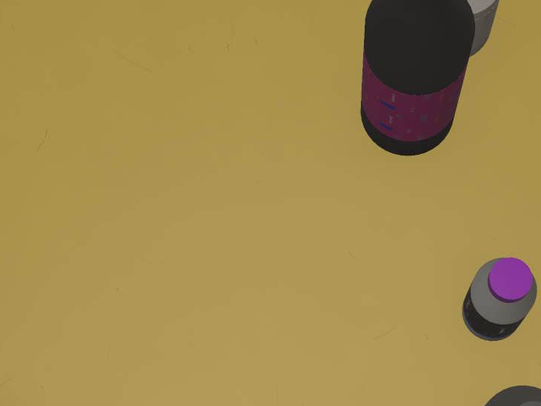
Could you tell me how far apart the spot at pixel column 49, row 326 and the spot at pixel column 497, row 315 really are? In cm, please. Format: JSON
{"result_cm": 35.2}
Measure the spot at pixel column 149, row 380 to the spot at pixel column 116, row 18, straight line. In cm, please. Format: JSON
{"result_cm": 30.2}
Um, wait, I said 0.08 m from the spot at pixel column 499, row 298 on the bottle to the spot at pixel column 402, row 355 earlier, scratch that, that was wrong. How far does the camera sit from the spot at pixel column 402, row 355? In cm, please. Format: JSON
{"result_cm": 112.4}
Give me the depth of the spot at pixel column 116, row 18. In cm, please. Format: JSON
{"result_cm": 120.5}
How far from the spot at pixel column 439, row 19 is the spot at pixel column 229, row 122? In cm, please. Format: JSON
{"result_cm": 28.1}
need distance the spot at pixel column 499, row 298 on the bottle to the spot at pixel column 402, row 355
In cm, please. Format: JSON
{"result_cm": 13.8}
